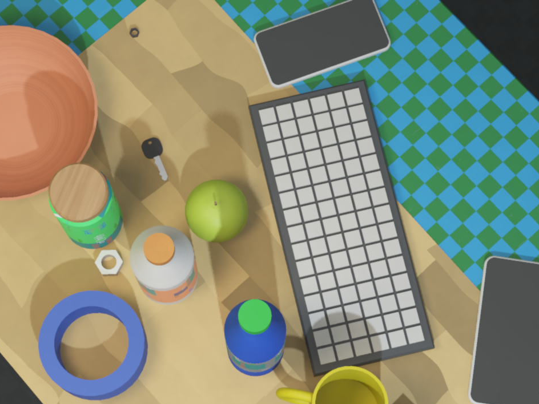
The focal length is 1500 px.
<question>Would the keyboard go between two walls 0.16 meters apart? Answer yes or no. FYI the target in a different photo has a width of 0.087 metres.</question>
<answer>Yes.</answer>
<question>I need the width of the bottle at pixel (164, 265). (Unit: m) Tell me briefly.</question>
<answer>That'd be about 0.06 meters.</answer>
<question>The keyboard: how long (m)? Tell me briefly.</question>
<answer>It's 0.3 meters long.</answer>
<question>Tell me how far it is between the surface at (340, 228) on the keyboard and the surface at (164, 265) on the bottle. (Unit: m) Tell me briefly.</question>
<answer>Somewhere around 0.22 meters.</answer>
